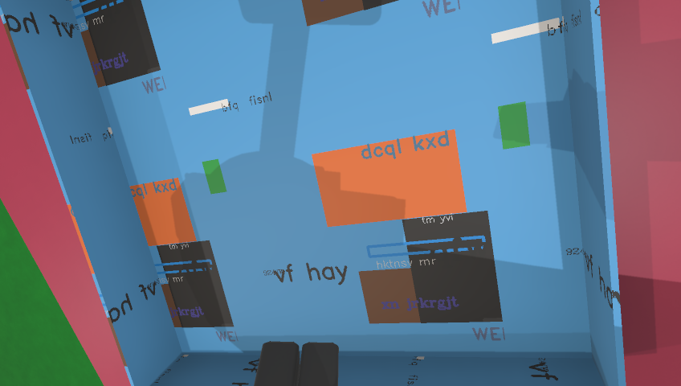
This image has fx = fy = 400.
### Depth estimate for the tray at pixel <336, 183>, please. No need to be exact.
9 inches.

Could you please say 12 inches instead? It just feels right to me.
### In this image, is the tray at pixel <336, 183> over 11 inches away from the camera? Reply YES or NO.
NO.

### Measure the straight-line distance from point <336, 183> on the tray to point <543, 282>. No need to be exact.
5 inches.

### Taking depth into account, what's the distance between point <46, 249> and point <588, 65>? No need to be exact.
15 inches.

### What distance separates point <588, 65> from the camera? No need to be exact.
6 inches.

